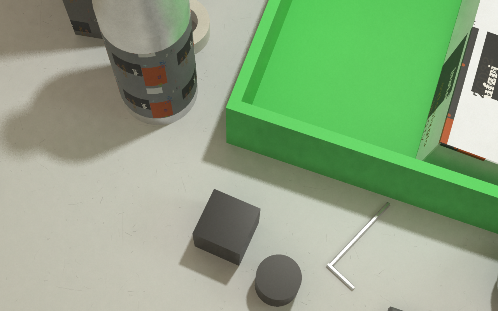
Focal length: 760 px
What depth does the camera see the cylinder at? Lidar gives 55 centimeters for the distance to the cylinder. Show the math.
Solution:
Depth = 55.0 cm (as stated)
There's nothing to calculate: the depth is 55.0 cm.
